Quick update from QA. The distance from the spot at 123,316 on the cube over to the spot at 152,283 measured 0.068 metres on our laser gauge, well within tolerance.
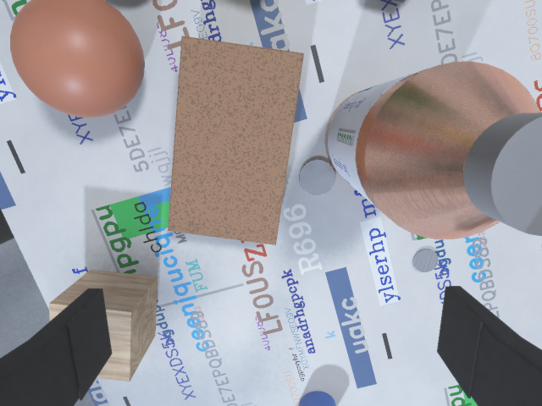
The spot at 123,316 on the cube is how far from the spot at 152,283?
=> 0.068 metres.
